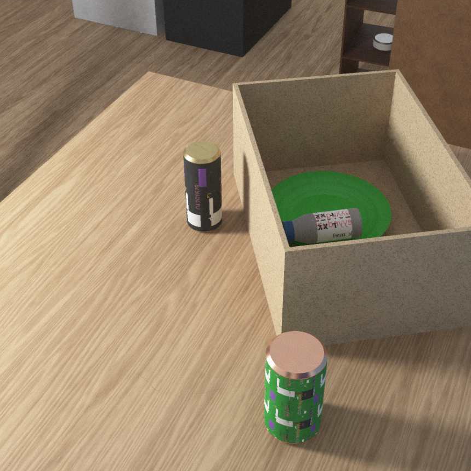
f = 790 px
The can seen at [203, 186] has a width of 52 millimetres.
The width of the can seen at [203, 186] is 52 millimetres.
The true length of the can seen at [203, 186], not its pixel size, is 140 millimetres.
